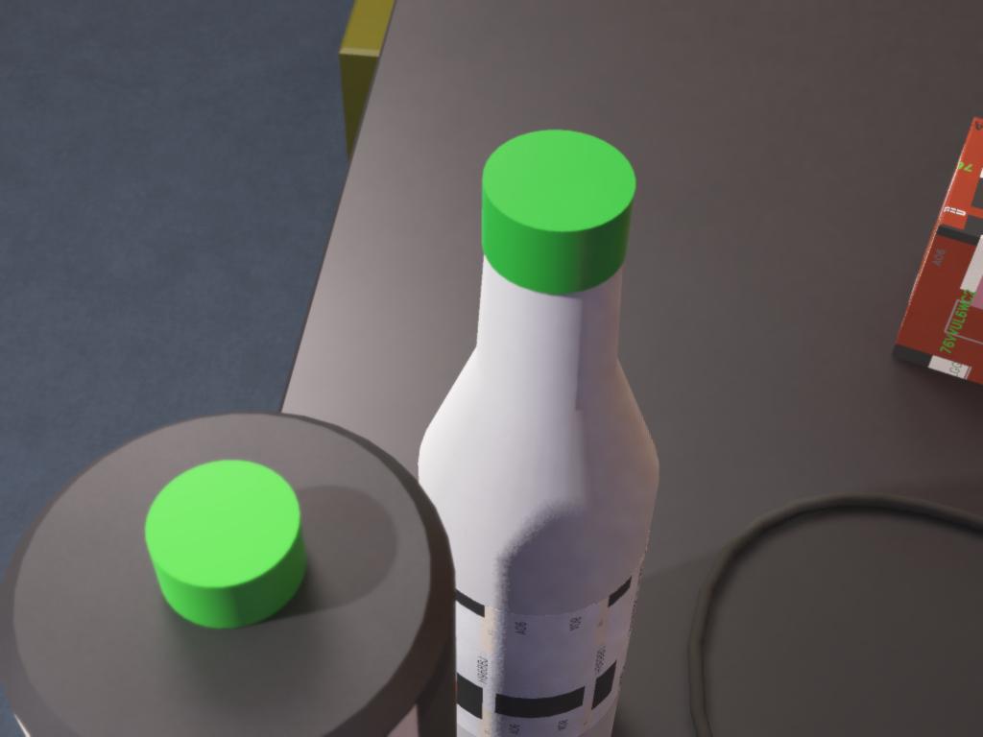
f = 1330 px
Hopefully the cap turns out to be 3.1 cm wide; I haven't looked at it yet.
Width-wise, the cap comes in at 2.3 cm.
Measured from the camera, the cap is 20.3 cm away.
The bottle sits 29.6 cm from the camera.
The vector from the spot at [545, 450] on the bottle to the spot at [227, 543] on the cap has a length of 10.7 cm.
